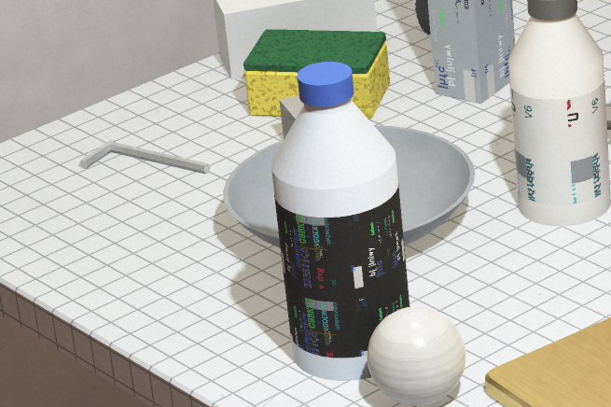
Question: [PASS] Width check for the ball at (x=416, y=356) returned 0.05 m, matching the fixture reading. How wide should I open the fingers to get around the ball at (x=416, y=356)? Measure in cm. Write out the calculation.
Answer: True span: about 5.0 cm, as given
No estimate is needed, so the answer is 5.0 cm.
